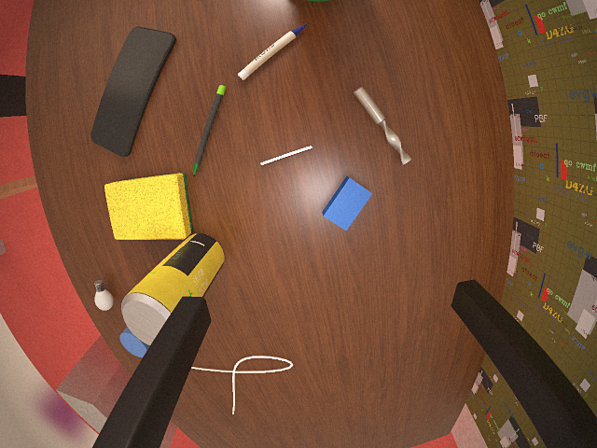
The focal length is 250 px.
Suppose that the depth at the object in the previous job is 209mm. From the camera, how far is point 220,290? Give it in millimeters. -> The camera sees point 220,290 at a depth of 294mm.
